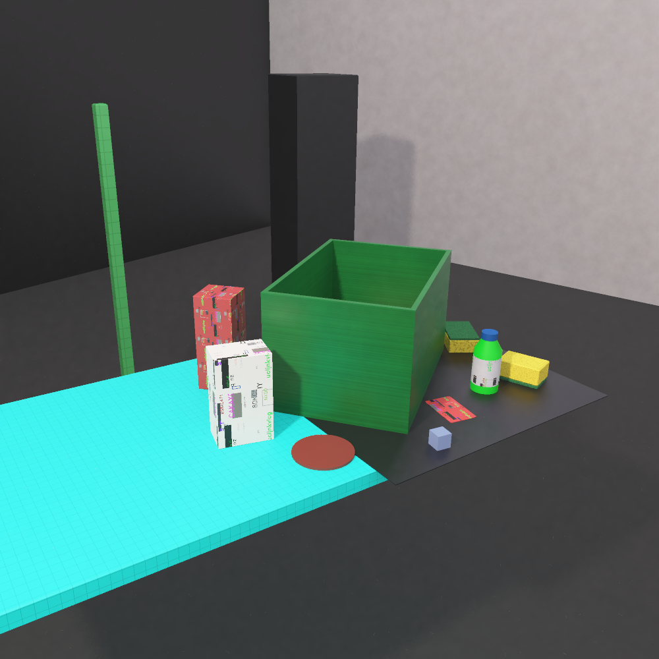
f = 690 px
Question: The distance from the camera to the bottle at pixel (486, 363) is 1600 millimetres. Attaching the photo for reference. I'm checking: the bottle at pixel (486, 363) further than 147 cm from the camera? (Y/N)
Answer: Y

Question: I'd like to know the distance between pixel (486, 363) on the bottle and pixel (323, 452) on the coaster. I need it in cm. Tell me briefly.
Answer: Straight line: 46.9 cm.

